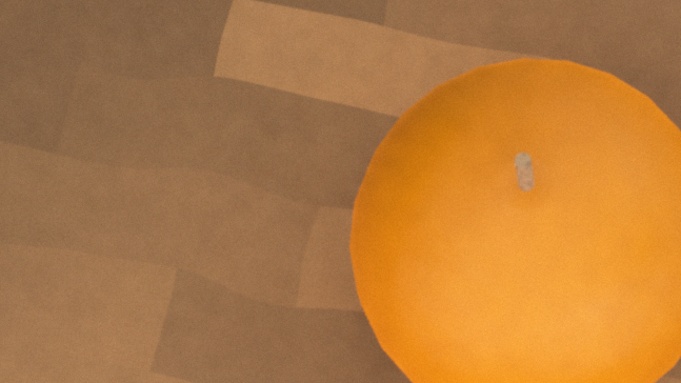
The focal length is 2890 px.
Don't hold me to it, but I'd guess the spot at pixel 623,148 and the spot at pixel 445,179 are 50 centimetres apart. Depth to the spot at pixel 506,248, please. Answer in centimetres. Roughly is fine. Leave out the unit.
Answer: 44
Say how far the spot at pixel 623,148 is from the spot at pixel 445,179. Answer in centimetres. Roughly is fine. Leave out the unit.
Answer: 3
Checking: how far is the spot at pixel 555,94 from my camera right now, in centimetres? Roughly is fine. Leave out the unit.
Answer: 45
